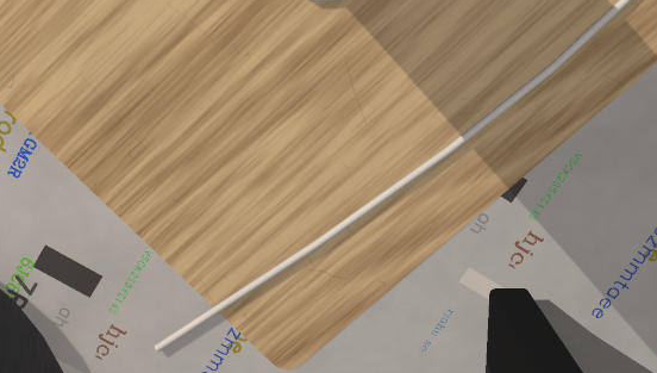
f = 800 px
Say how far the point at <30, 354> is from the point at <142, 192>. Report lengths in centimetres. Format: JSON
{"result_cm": 10.3}
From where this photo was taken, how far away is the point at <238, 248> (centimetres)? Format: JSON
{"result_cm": 41.4}
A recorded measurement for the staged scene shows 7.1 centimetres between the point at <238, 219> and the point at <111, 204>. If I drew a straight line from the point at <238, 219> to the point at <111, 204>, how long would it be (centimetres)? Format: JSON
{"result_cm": 7.1}
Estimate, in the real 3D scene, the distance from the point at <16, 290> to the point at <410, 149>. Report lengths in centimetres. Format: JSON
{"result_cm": 23.7}
